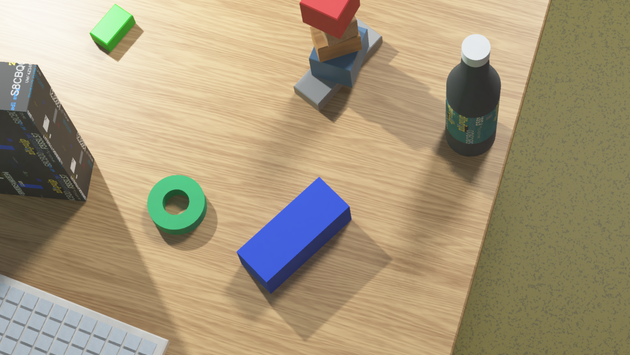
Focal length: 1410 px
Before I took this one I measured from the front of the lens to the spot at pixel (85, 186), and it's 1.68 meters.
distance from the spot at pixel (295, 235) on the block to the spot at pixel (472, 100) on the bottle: 0.26 meters
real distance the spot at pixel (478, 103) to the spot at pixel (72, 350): 0.54 meters
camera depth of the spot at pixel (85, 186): 1.68 meters
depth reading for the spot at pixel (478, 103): 1.54 meters
